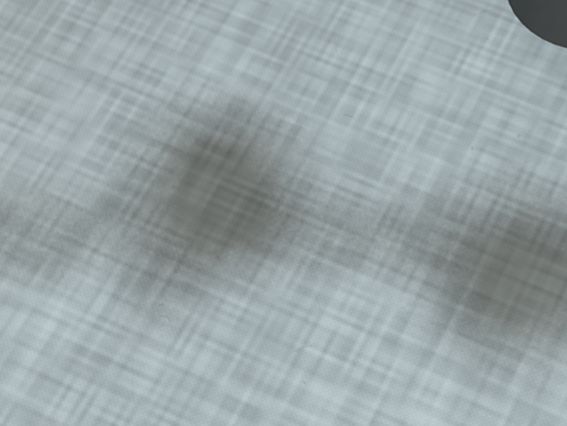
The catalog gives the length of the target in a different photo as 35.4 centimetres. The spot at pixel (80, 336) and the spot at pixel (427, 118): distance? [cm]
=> 22.6 centimetres
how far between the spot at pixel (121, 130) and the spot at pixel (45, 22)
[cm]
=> 9 centimetres
